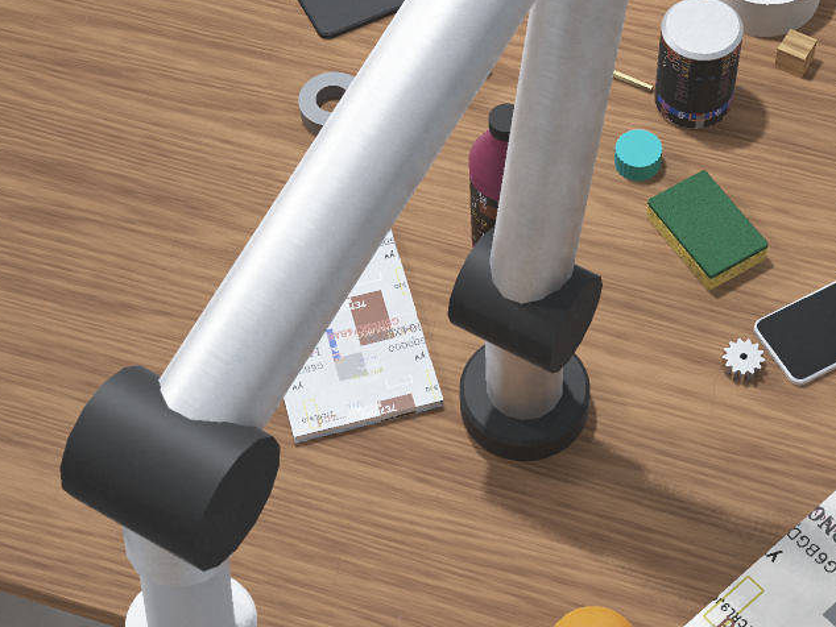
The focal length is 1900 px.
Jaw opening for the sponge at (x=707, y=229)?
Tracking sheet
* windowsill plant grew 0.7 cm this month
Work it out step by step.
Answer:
Distance ≈ 171.2 cm
Endpoints: (678, 252), (735, 205)
Span in pixels = sqrt((735 - 678)^2 + (252 - 205)^2) = 74 px
True span = distance * span in pixels / focal length = 171.2 * 74 / 1900 = 6.7 cm
